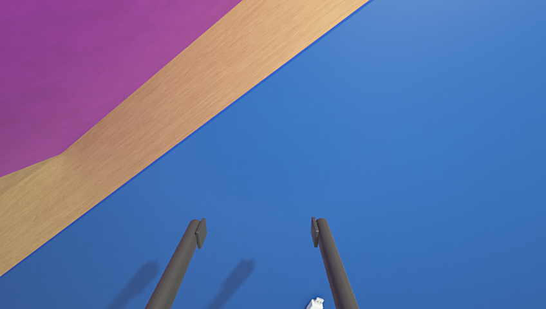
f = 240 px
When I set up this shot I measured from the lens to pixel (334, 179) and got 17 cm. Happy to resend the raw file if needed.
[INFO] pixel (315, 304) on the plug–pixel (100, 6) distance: 49.6 cm
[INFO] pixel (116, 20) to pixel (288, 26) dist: 51.4 cm
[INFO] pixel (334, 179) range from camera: 17 cm
